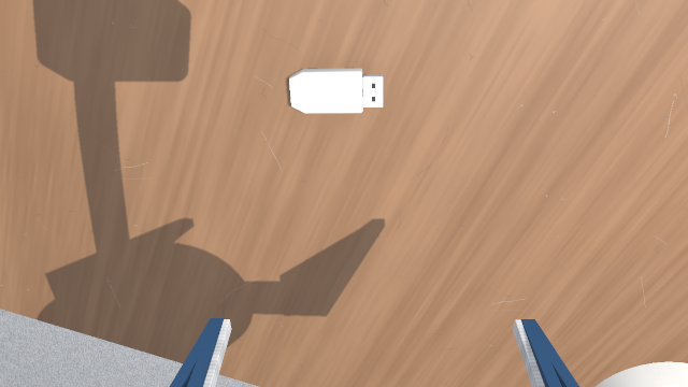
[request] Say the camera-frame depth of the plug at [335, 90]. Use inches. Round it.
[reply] 9 inches
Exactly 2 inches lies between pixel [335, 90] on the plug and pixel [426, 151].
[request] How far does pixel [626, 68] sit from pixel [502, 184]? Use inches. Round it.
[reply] 3 inches
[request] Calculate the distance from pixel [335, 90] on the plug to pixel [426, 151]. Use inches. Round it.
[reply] 2 inches
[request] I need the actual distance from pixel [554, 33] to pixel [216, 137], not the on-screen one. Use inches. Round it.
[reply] 6 inches
